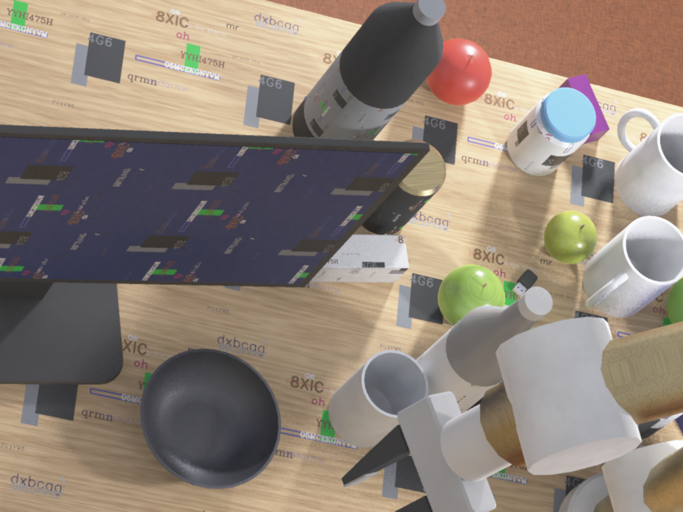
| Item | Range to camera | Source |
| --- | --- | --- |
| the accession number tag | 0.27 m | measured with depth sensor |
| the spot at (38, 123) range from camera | 2.77 m |
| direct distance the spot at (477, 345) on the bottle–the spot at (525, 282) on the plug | 0.29 m |
